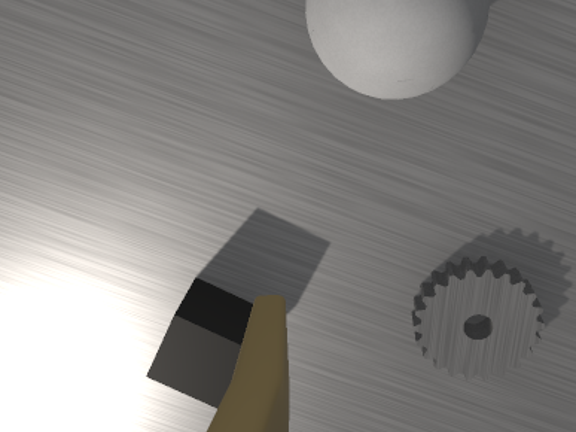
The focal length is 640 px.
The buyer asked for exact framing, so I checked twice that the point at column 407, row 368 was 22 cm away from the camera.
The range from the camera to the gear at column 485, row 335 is 20.2 cm.
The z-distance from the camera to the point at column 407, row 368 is 22 cm.
